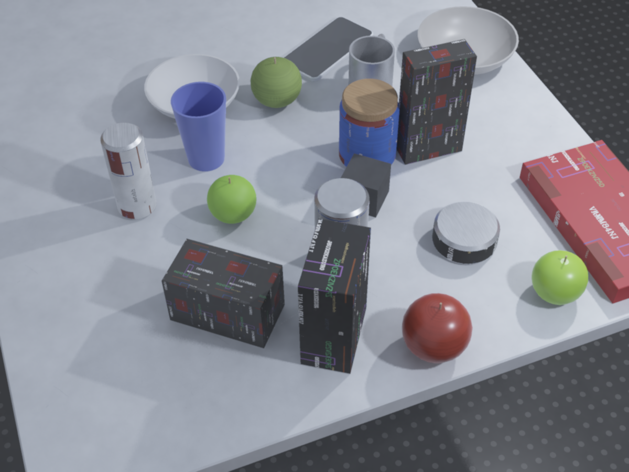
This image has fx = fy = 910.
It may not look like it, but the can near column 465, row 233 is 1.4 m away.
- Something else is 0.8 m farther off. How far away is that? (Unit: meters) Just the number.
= 2.2
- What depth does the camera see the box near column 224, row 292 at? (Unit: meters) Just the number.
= 1.26
